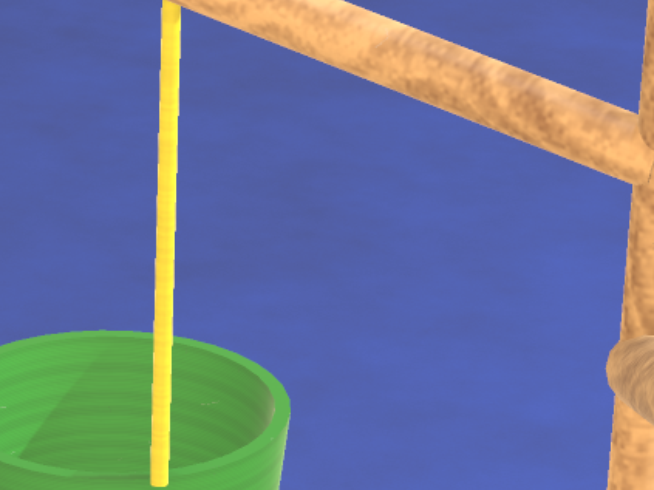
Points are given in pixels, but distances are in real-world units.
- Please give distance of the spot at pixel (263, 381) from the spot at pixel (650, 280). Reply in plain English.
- Between the spot at pixel (263, 381) and the spot at pixel (650, 280), the distance is 5 in.
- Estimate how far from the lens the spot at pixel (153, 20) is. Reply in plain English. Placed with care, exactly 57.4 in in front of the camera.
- The spot at pixel (153, 20) sits 57.4 in from the camera.
